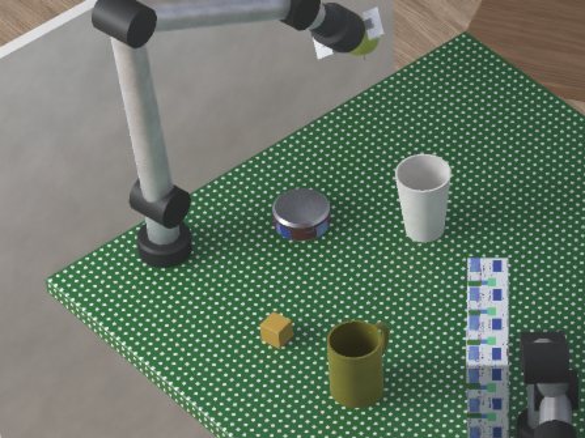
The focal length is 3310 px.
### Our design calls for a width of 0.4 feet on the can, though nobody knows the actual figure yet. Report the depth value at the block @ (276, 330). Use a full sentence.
The range from the camera to the block @ (276, 330) is 15.4 feet.

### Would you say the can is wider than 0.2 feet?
Yes.

